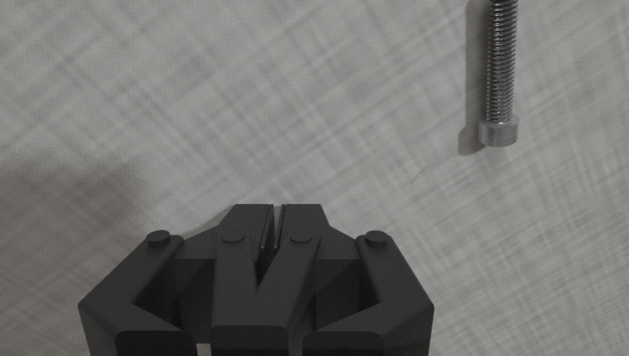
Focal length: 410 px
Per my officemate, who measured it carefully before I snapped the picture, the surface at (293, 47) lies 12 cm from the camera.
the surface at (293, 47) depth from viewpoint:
12 cm
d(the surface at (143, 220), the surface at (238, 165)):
4 cm
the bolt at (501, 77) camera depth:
13 cm
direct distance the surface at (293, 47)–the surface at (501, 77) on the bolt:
6 cm
